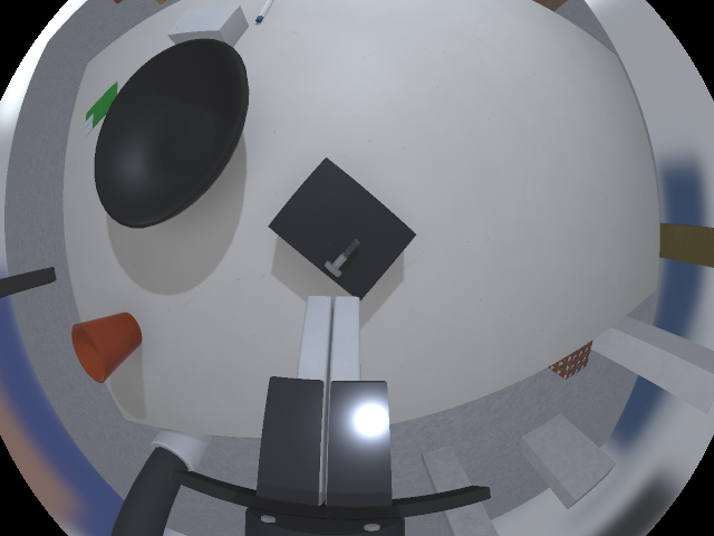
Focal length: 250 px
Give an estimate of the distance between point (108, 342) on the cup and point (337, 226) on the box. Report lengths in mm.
Around 280 millimetres, point to point.
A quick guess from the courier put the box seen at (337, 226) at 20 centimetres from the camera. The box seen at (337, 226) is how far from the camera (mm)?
Roughly 188 millimetres.
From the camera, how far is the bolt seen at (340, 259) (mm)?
Estimated at 182 millimetres.
